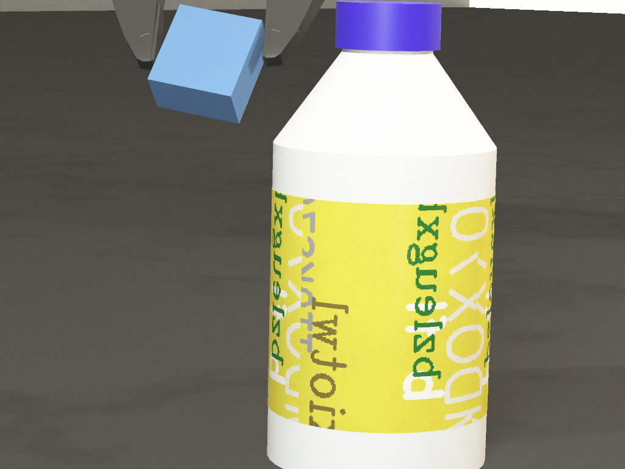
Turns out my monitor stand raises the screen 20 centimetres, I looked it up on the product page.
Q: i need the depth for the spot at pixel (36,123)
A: roughly 155.4 centimetres
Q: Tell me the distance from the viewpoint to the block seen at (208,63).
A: roughly 61.7 centimetres
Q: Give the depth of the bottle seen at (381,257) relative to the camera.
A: roughly 49.5 centimetres
